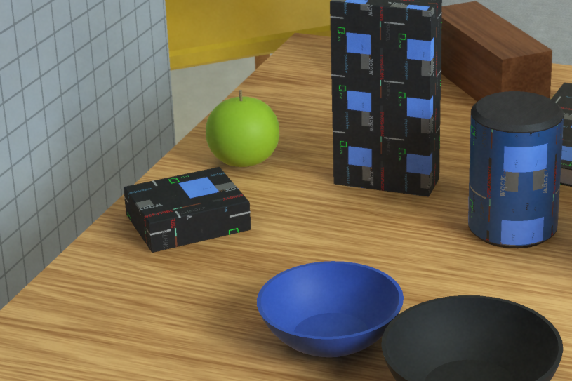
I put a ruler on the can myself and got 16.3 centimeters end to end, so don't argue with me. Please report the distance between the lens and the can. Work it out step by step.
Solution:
Physical size ≈ 16.3 cm (given)
Opposite edges: (513, 248), (517, 91)
Size in the image = √((517 − 513)² + (248 − 91)²) = 157 px
Focal length ≈ 1410 px
Distance from the camera = focal length × physical size / size in the image = 1410 × 16.3 / 157 = 146.4 cm
